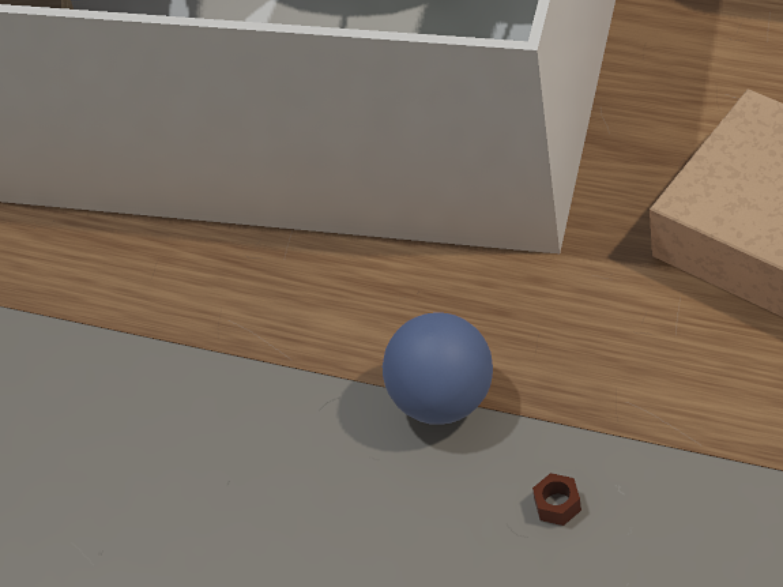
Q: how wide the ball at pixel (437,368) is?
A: About 4 centimeters
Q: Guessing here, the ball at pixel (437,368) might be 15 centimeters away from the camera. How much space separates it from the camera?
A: About 80 centimeters
